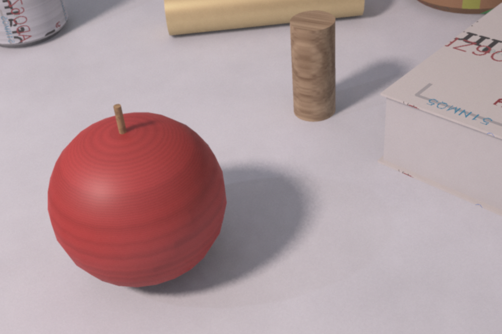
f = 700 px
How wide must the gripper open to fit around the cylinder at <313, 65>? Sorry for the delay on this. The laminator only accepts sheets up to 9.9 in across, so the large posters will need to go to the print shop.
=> My estimate is 0.7 in.
